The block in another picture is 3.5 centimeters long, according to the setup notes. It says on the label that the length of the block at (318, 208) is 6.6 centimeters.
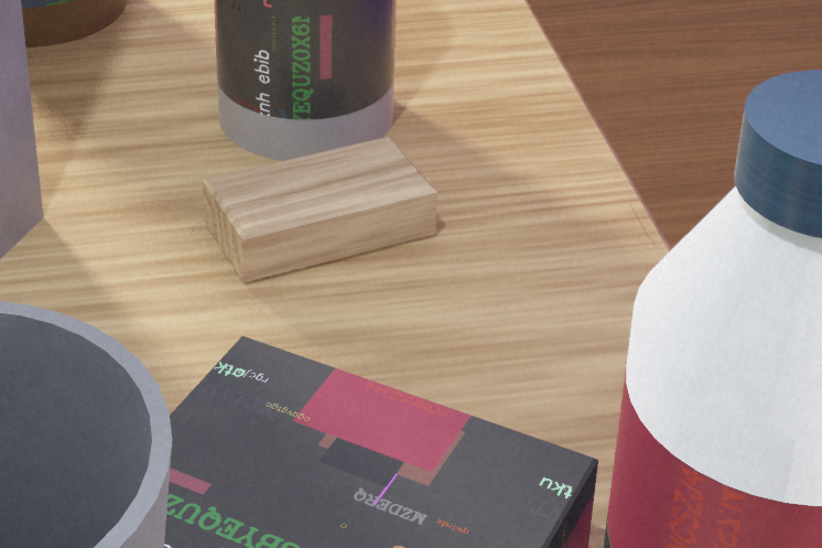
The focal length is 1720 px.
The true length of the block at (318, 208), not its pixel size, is 6.6 centimeters.
